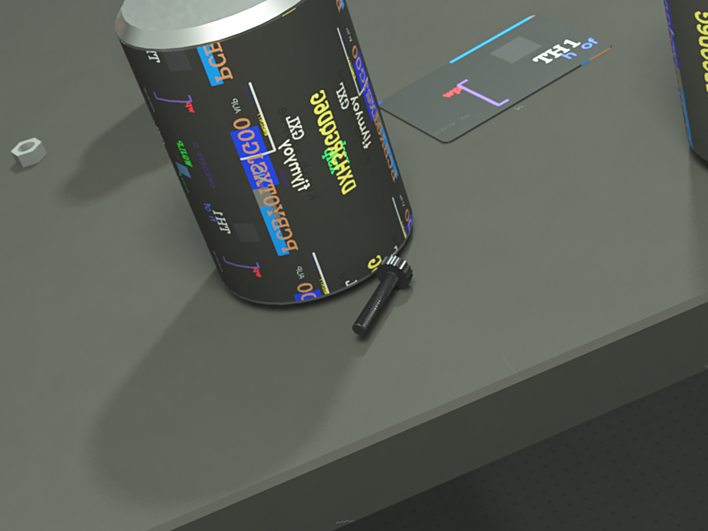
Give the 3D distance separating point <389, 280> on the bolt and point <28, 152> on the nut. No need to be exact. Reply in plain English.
About 23cm, straight-line.

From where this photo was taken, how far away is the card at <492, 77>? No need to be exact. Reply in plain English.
It's about 57cm away.

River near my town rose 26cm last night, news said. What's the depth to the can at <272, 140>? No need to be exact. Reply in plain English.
It's 44cm away.

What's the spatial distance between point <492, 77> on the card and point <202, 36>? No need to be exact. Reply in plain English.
roughly 18cm

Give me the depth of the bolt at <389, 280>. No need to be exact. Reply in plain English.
Estimated at 46cm.

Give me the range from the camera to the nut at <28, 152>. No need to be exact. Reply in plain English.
Somewhere near 62cm.

